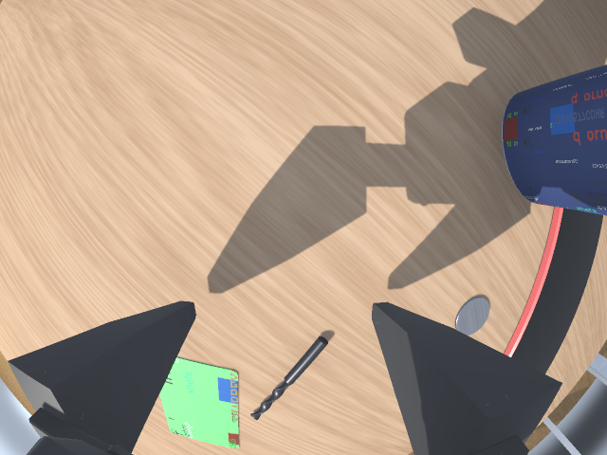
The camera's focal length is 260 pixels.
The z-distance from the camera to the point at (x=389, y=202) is 111 mm.
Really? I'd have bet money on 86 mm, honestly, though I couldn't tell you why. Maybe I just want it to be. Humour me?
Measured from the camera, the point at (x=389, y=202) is 111 mm away.
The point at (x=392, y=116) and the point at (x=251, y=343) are 128 mm apart.
